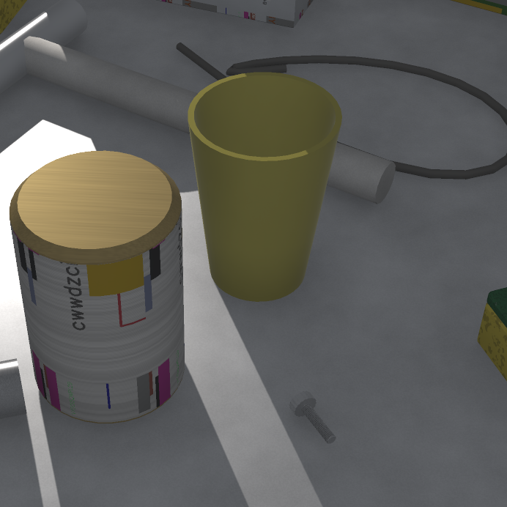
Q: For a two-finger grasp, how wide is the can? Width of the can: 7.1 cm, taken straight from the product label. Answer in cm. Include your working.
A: Physical size ≈ 7.1 cm (from the question)
No estimate is needed, so the answer is 7.1 cm.
